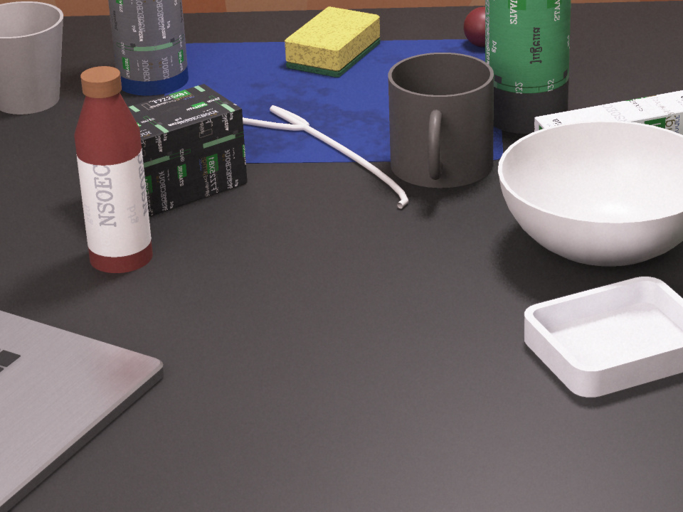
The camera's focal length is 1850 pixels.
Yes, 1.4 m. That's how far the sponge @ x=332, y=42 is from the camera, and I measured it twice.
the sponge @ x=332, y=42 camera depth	1.4 m.
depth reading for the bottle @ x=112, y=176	1.13 m.
